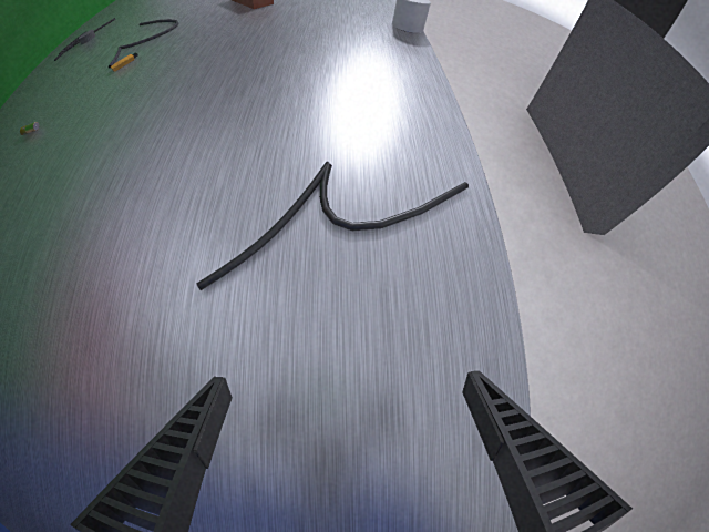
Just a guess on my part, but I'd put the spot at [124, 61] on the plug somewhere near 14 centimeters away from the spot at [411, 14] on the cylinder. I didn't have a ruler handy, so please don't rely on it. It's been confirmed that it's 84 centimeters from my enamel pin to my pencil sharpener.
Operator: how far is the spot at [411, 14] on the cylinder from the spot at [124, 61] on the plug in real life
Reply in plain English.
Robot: The Euclidean distance from the spot at [124, 61] on the plug to the spot at [411, 14] on the cylinder measures 46.5 centimeters.
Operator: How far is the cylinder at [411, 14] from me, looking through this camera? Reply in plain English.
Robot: The cylinder at [411, 14] sits 35.4 centimeters from the camera.
